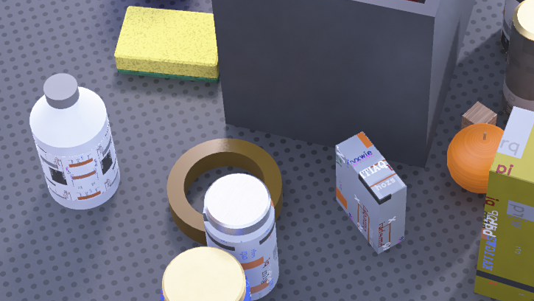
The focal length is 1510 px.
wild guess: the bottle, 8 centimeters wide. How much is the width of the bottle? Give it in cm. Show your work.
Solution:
Distance ≈ 136.4 cm
Edge pixels: (37, 151), (109, 130)
Size in pixels = √((109 - 37)² + (151 - 130)²) = 75 px
Physical size = distance × size in pixels / focal length = 136.4 × 75 / 1510 = 6.8 cm
